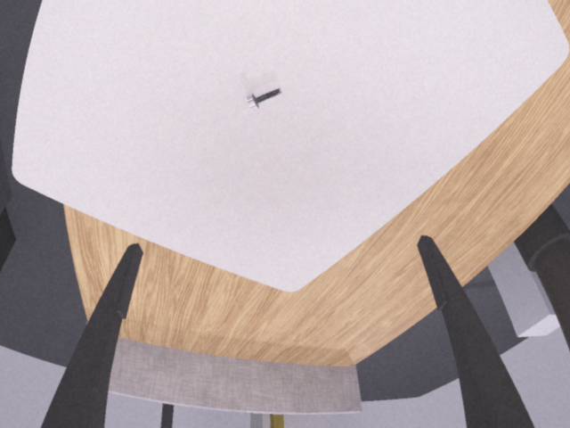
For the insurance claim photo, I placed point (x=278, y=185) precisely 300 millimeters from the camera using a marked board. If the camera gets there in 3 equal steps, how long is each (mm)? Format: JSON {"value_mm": 100}
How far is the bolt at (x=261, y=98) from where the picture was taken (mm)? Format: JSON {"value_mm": 229}
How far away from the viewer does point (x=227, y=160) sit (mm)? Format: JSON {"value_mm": 276}
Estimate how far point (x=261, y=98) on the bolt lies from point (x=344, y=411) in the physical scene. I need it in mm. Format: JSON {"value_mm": 634}
